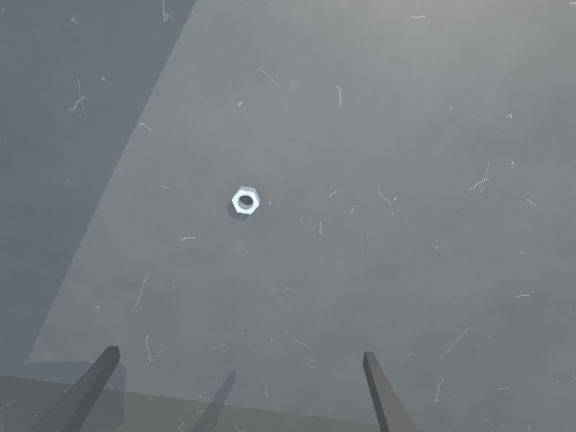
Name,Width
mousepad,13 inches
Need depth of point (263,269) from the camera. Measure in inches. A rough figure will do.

10 inches.

